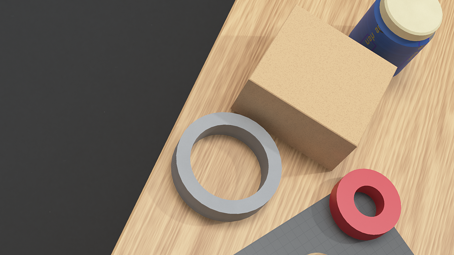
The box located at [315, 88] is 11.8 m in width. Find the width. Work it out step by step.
11.8 m can't be right, so I'll go by the picture.
Distance ≈ 77.2 cm
Edge pixels: (263, 56), (369, 122)
Apparent size = √((369 − 263)² + (122 − 56)²) = 125 px
Focal length ≈ 820 px
Real size = distance × apparent size ÷ focal length = 77.2 × 125 ÷ 820 = 11.8 cm
